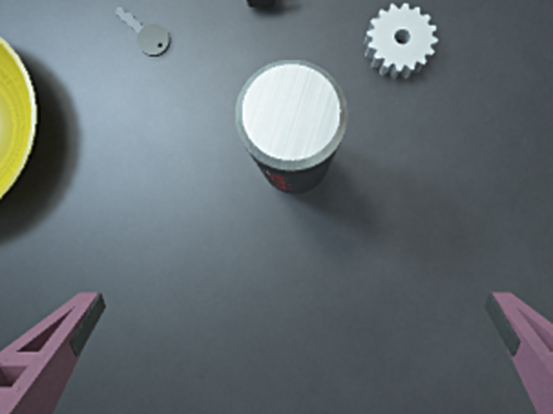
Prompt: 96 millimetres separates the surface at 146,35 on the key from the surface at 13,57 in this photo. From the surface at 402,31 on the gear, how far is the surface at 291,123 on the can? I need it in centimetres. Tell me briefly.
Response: Straight line: 18.1 cm.

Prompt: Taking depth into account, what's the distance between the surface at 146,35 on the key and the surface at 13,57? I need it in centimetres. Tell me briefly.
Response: 9.6 cm, as you mentioned.

